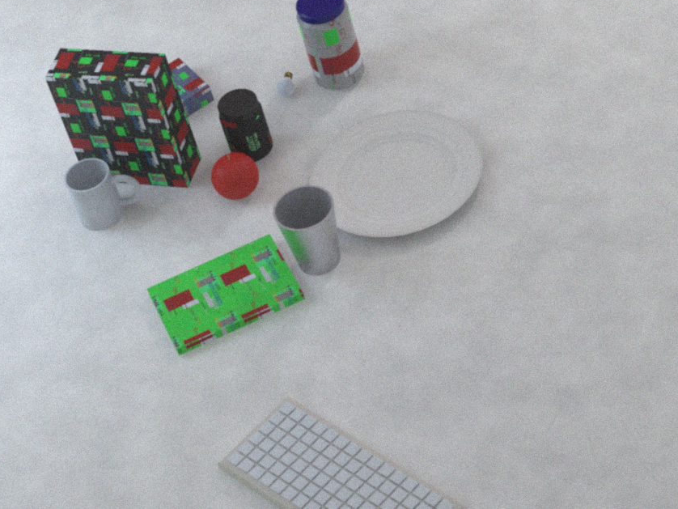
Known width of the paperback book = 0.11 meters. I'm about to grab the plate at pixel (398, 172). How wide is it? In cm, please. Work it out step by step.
Depth ≈ 319.8 cm
Opposite edges: (335, 208), (469, 131)
Apparent size = √((469 − 335)² + (208 − 131)²) = 155 px
Focal length ≈ 2330 px
Actual size = depth × apparent size / focal length = 319.8 × 155 / 2330 = 21.3 cm
